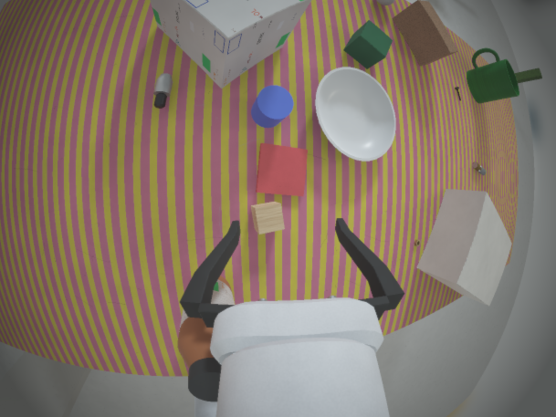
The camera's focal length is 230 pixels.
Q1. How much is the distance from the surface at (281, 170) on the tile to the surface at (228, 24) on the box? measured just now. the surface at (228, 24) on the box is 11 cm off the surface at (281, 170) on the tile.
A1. 11 cm

